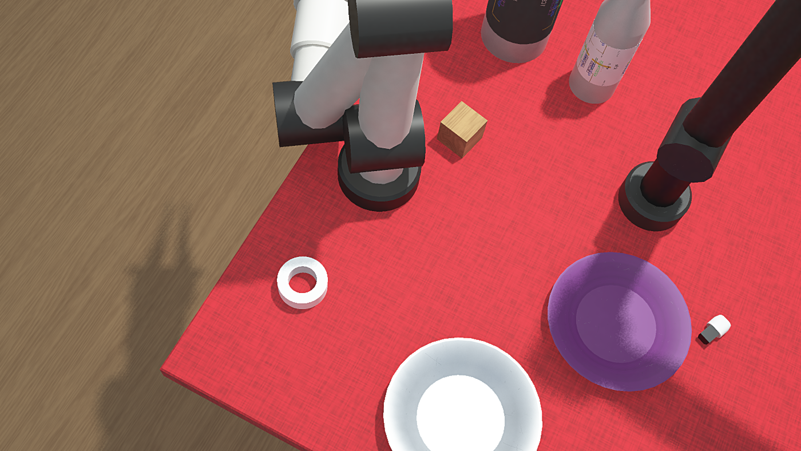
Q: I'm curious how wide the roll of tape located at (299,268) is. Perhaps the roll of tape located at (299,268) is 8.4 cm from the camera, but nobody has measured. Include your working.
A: Depth ≈ 97.4 cm
Opposite edges: (277, 282), (327, 282)
Size in pixels = 327 - 277 = 50 px
Focal length ≈ 890 px
Real size = depth * size in pixels / focal length = 97.4 * 50 / 890 = 5.5 cm
